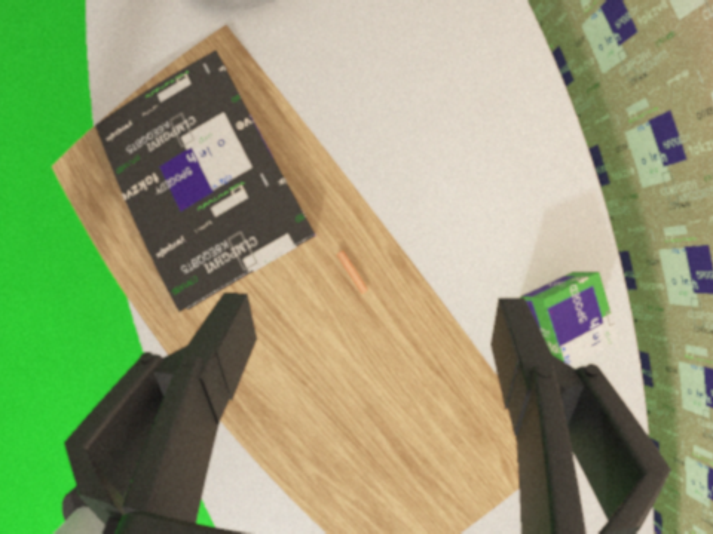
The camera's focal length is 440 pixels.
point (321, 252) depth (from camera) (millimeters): 417
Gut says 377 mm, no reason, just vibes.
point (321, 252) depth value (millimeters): 417
